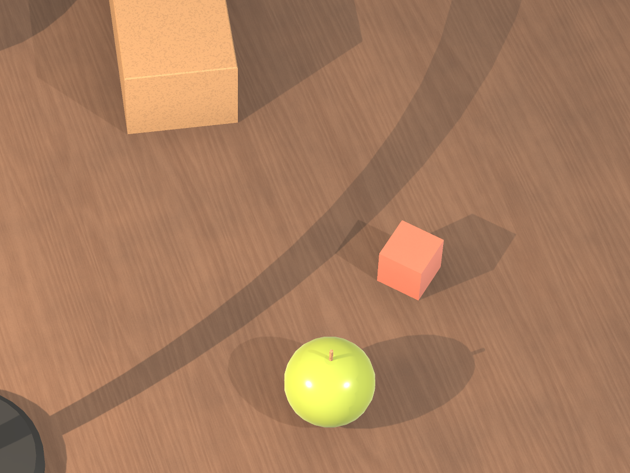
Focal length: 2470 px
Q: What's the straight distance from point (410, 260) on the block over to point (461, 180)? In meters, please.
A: 0.11 metres
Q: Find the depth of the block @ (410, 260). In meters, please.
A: 1.68 metres
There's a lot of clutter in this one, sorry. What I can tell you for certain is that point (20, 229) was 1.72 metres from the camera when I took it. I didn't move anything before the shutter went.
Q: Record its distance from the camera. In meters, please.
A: 1.72 metres
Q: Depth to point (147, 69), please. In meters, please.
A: 1.72 metres
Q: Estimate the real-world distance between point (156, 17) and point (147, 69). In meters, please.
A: 0.05 metres
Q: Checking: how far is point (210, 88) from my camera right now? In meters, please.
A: 1.74 metres
